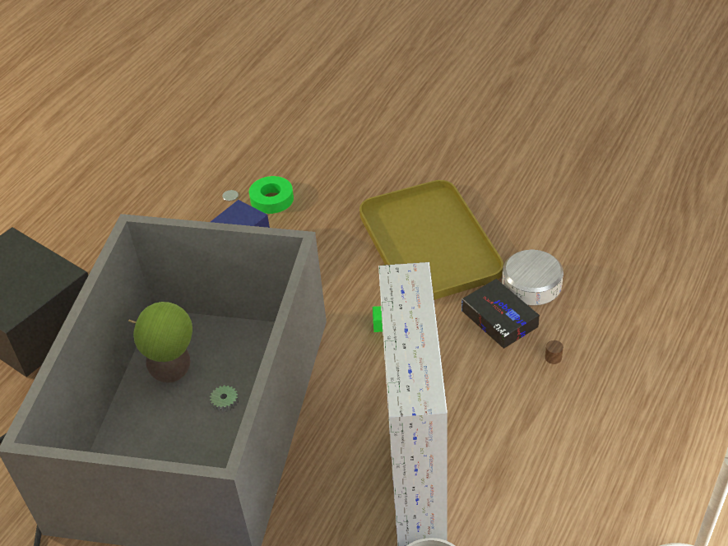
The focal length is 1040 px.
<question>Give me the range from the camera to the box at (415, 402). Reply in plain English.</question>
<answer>979 mm from the camera.</answer>
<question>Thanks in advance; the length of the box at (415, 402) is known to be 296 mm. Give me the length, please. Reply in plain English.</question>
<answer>296 mm.</answer>
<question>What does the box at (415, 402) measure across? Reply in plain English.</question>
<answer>54 mm wide.</answer>
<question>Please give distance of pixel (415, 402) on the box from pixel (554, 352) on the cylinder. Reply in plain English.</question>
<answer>441 mm</answer>
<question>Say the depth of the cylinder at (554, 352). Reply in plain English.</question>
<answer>1381 mm.</answer>
